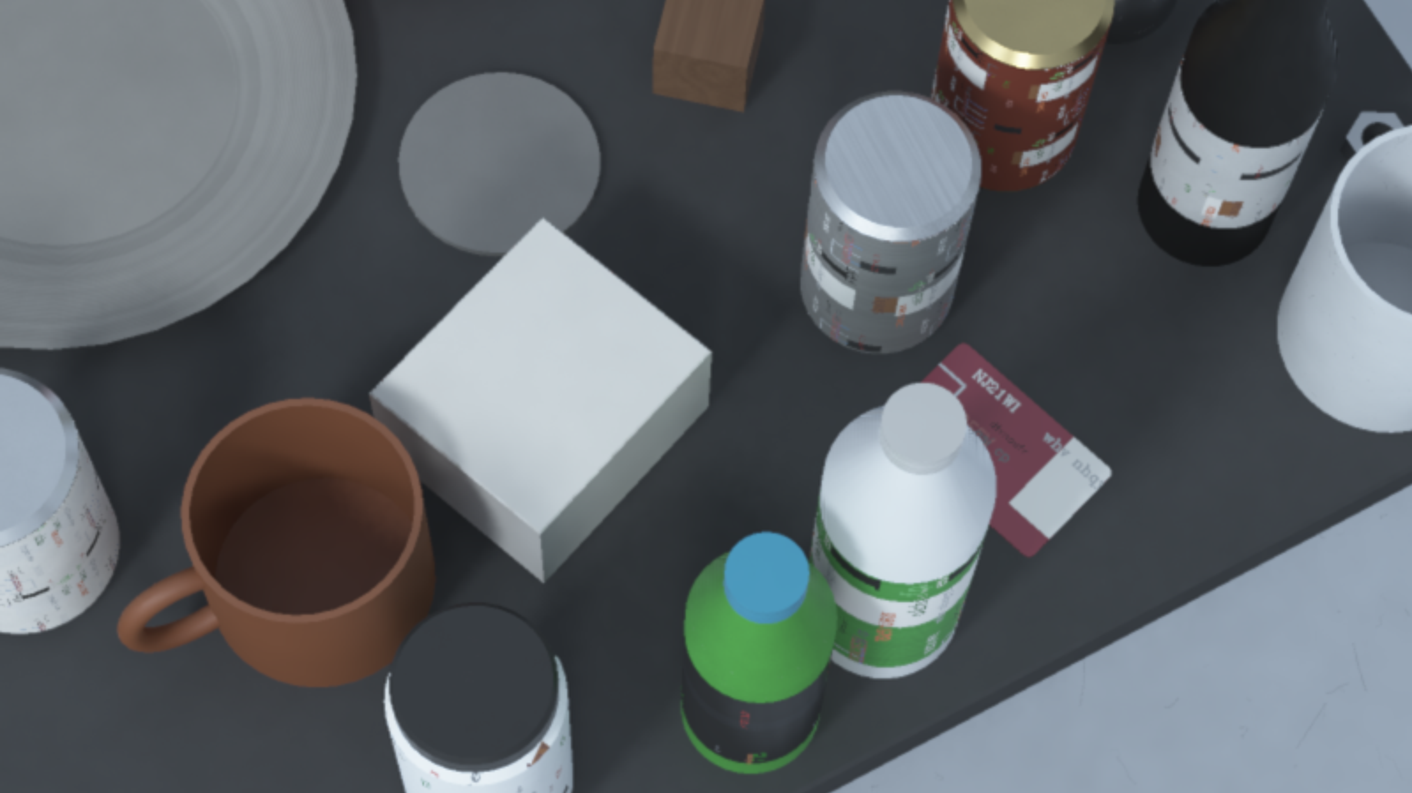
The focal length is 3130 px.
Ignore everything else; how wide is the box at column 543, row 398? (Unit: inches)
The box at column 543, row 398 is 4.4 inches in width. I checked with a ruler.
4.4 inches.
